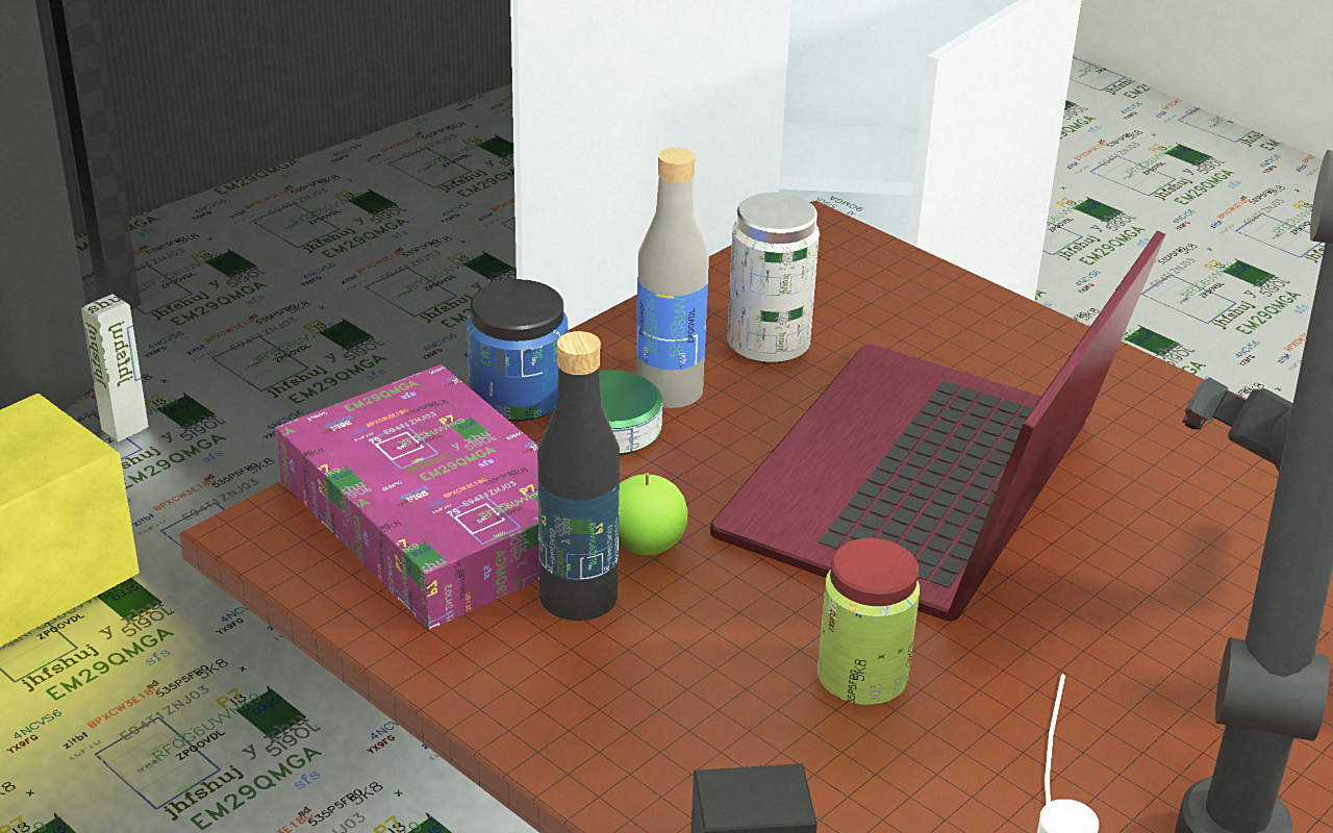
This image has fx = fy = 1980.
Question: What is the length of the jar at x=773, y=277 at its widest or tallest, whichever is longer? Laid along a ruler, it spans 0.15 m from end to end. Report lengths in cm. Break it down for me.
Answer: Actual size = 15.0 cm (as stated)
So the length is 15.0 cm.
